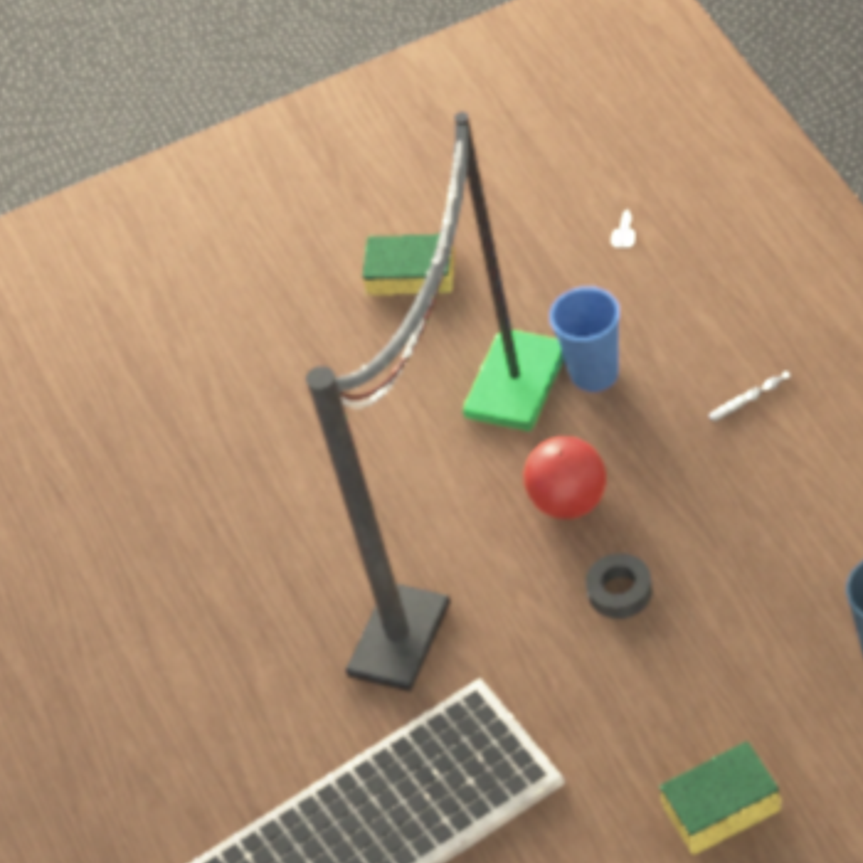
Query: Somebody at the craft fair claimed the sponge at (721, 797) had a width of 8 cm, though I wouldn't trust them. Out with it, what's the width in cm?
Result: 9
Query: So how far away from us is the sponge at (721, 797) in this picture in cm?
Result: 220
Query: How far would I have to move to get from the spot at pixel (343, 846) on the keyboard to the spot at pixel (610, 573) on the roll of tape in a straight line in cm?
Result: 35
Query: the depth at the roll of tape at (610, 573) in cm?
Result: 238
